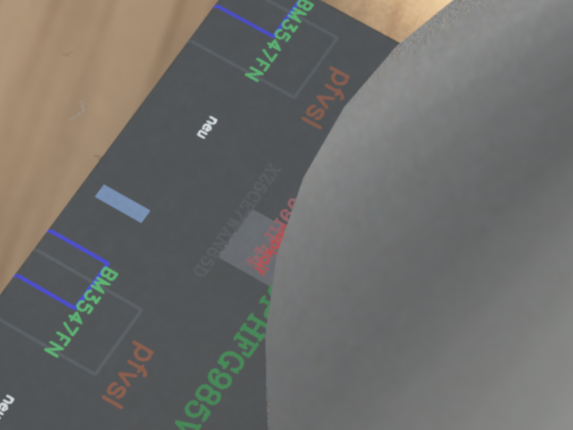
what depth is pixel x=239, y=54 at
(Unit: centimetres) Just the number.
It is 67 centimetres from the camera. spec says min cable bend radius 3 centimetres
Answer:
67
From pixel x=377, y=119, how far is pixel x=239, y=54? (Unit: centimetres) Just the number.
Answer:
31
